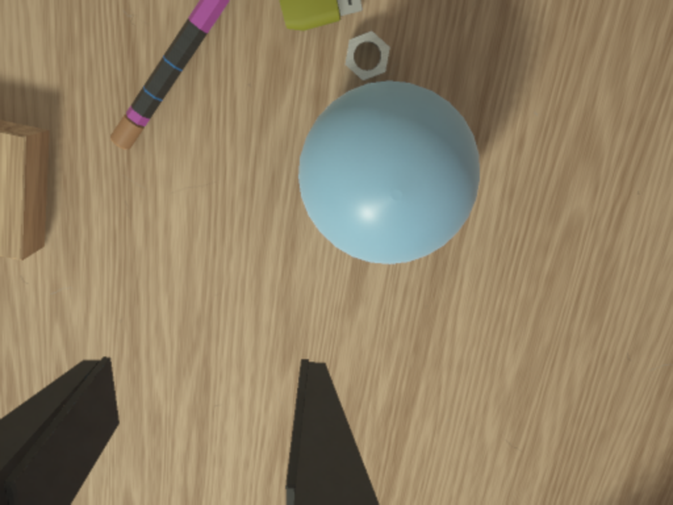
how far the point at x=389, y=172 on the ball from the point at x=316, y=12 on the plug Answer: 7.9 centimetres
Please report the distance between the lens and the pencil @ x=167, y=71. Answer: 22.1 centimetres
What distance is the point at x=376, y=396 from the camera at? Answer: 27.9 centimetres
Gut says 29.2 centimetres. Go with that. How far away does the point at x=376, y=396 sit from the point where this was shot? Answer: 27.9 centimetres
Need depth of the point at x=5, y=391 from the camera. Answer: 28 centimetres
